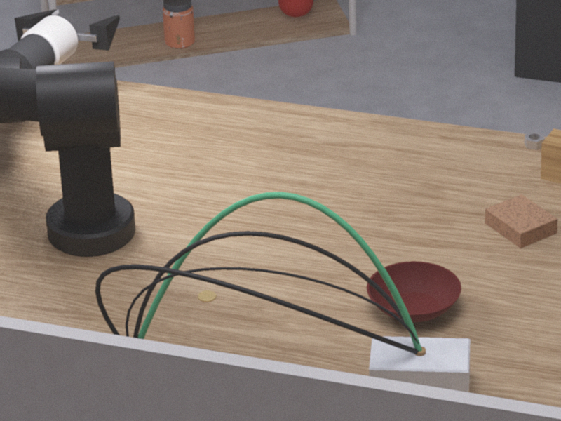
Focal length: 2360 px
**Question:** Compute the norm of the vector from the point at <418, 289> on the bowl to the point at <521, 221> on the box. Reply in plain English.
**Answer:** The vector from the point at <418, 289> on the bowl to the point at <521, 221> on the box has a length of 0.19 meters.

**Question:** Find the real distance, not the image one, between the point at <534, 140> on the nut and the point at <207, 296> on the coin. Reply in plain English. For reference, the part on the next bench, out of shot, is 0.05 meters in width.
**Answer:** As the crow flies, the point at <534, 140> on the nut to the point at <207, 296> on the coin is 0.57 meters.

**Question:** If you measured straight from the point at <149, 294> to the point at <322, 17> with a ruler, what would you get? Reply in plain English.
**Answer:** A straight line from the point at <149, 294> to the point at <322, 17> would be 2.41 meters long.

